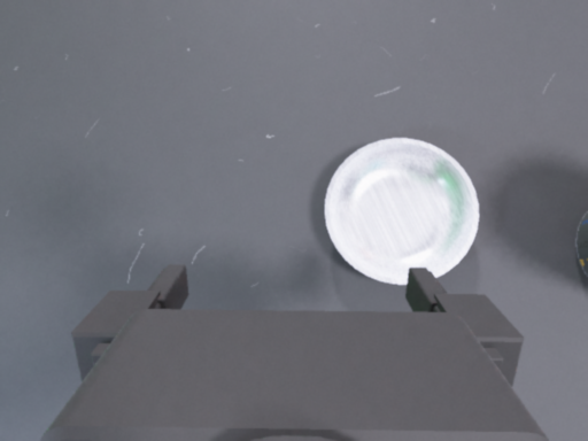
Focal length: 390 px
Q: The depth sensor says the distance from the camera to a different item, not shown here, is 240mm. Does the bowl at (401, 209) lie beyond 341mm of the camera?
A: nope
